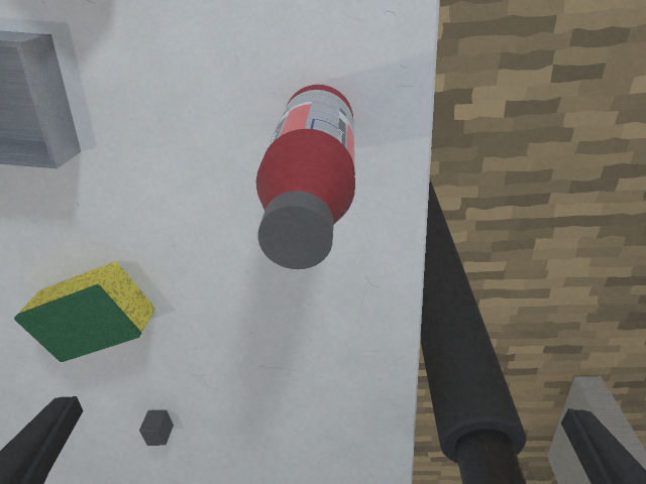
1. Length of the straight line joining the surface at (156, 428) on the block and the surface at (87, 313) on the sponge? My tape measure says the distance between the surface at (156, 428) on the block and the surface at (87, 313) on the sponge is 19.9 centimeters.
19.9 centimeters
